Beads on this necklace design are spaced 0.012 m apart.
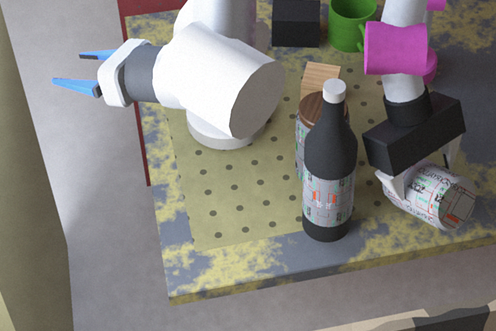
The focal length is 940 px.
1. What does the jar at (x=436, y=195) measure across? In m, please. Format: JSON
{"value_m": 0.11}
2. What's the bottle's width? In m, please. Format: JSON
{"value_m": 0.07}
